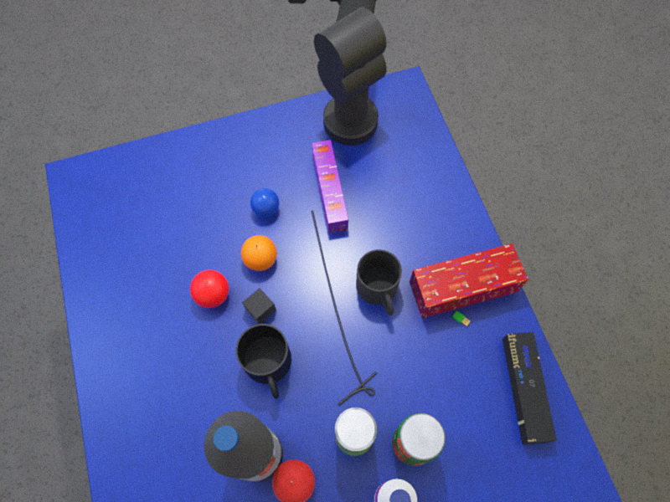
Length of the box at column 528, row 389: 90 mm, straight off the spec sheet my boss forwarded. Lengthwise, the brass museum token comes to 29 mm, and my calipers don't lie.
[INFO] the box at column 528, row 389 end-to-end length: 90 mm
